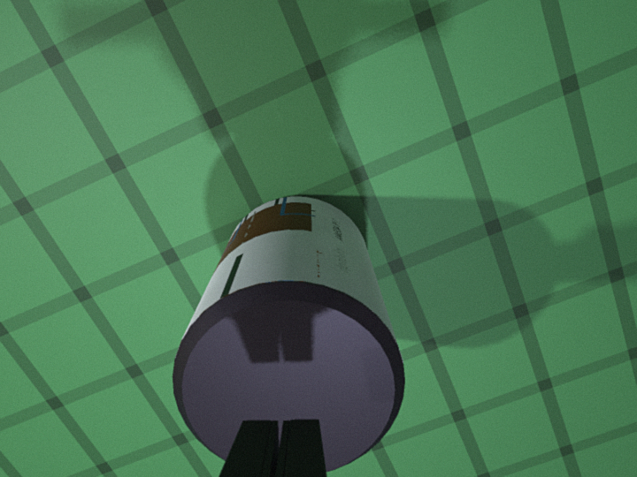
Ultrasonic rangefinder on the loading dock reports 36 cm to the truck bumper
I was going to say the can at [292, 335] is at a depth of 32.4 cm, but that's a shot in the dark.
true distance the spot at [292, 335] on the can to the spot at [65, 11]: 18 cm
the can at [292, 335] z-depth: 14 cm
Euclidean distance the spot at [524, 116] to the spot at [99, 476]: 32.3 cm
